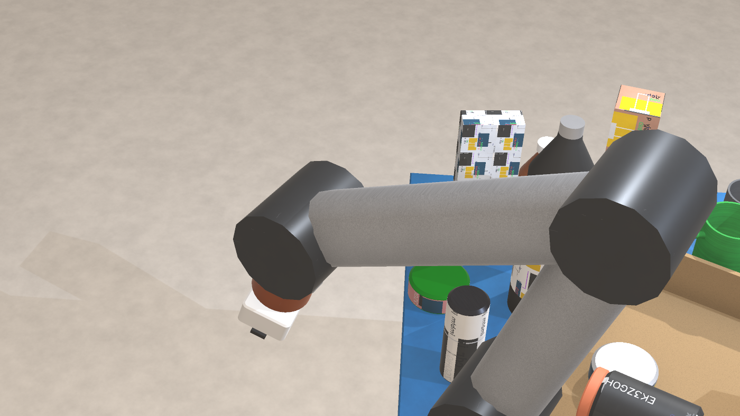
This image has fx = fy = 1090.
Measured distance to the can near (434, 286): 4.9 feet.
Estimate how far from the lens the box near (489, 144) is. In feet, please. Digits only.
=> 5.2
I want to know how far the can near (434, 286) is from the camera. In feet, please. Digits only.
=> 4.9
